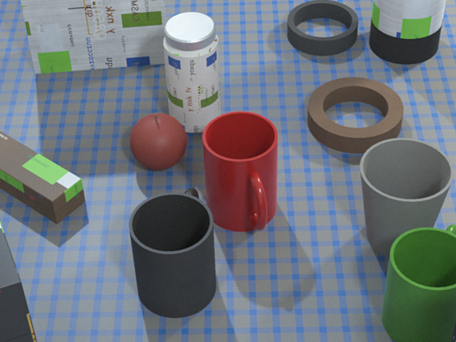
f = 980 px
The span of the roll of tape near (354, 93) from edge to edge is 0.109 m.
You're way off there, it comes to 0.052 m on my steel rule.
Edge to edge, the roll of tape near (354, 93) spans 0.052 m.
